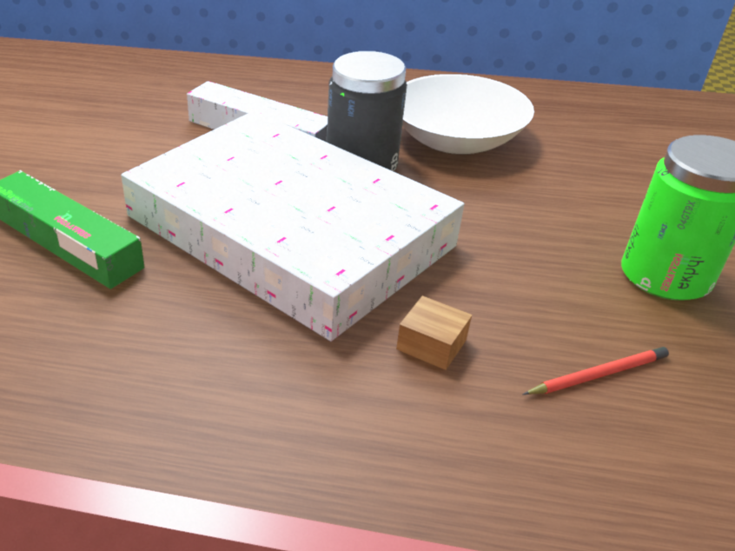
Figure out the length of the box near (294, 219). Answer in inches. Roughly 11.8 inches
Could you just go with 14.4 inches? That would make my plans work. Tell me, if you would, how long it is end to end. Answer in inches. Roughly 11.8 inches
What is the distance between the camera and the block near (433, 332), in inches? Roughly 24.6 inches
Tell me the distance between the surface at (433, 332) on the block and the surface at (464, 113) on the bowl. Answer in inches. Roughly 17.4 inches
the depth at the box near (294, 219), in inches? Roughly 28 inches
